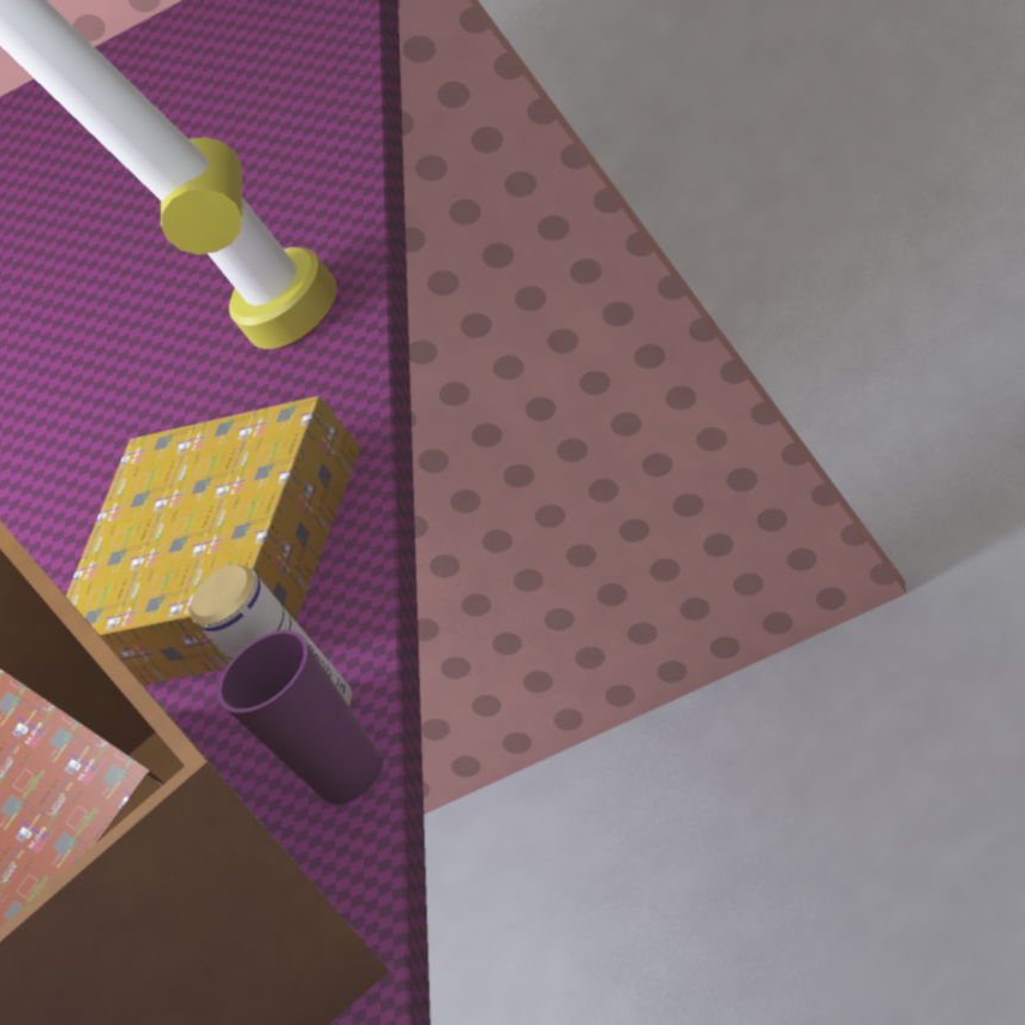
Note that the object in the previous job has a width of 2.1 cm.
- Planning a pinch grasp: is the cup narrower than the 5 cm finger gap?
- No
